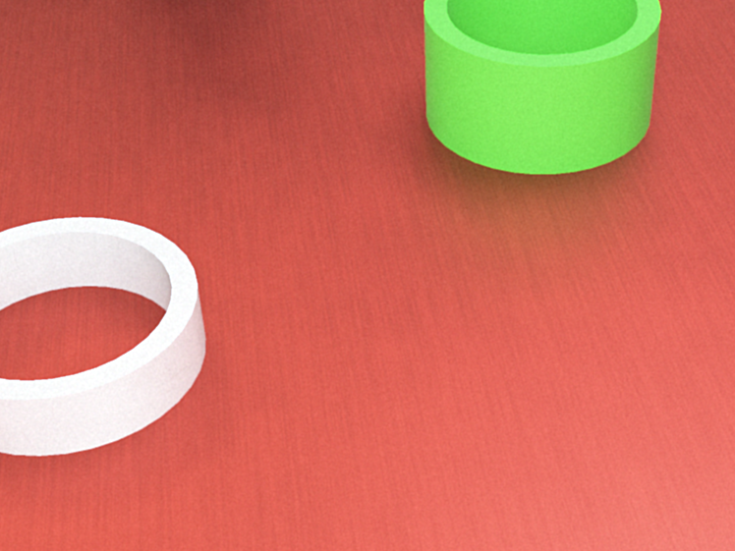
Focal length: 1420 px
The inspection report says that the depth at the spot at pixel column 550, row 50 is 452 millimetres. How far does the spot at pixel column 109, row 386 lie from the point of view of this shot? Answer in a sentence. It's 321 millimetres away.
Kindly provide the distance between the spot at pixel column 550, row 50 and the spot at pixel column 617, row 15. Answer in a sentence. It comes to 30 millimetres.
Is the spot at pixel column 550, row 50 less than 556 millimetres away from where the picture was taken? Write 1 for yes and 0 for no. 1
